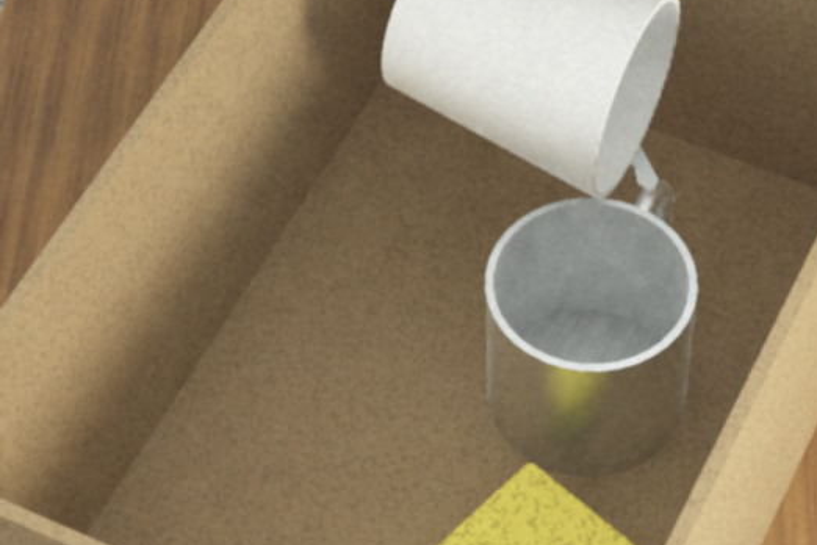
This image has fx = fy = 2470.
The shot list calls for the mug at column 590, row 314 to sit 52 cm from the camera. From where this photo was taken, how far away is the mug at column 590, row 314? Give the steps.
Real size ≈ 8.3 cm
Opposite edges: (487, 331), (692, 327)
Apparent size = sqrt((692 - 487)^2 + (331 - 327)^2) = 205 px
Distance = focal length * real size / apparent size = 2470 * 8.3 / 205 = 100.0 cm
